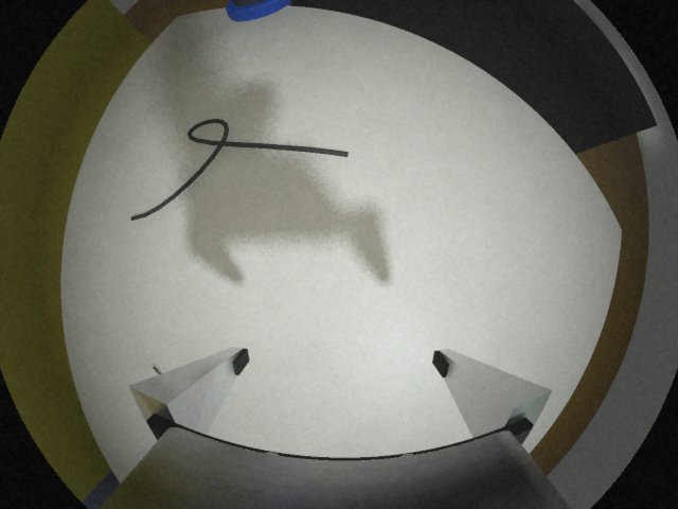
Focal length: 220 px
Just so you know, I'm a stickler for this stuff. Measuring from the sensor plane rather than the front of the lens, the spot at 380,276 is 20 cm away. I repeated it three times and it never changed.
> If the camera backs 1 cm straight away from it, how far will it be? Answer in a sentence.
That would be 21 cm.
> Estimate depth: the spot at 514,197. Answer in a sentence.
It's 19.9 cm away.
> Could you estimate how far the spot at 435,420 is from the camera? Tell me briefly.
Depth: 20.8 cm.
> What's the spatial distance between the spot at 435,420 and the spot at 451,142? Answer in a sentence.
I get 33 cm.
